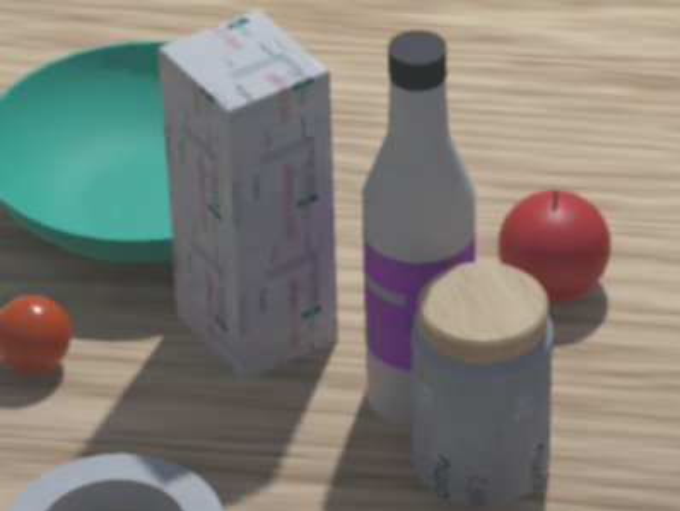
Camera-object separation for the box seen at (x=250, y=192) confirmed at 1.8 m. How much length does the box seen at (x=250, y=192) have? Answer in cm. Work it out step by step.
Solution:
Distance ≈ 180.0 cm, as given
Edges: (240, 15), (266, 370)
Span in pixels = √((266 - 240)² + (370 - 15)²) = 356 px
Focal length ≈ 3310 px
Physical span = distance × span in pixels / focal length = 180.0 × 356 / 3310 = 19.4 cm
